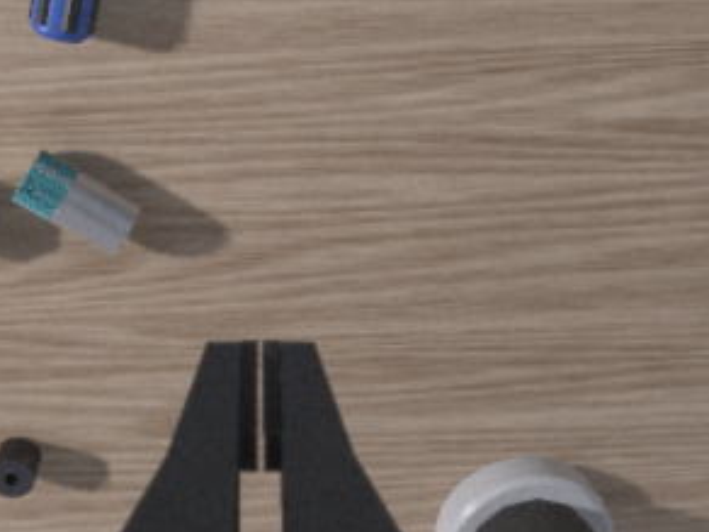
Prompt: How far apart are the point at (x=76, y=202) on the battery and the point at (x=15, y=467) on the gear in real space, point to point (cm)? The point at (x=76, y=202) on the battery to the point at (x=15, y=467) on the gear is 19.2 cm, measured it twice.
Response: I get 19.2 cm.

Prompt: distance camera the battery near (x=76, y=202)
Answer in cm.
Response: The depth is 52.9 cm.

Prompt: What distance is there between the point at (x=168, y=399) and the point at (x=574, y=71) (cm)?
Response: 33.6 cm

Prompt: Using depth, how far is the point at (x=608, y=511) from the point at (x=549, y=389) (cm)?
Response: Straight line: 11.7 cm.

